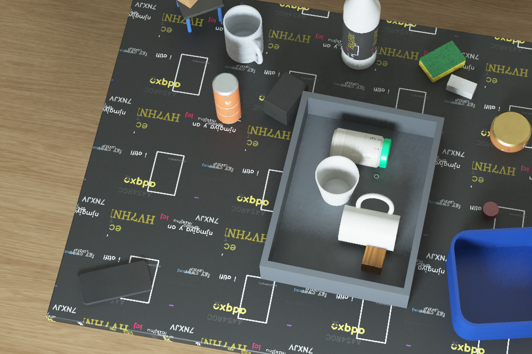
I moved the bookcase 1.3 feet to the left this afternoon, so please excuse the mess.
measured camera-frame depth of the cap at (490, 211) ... 8.3 feet
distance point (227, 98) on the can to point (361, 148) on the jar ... 1 foot
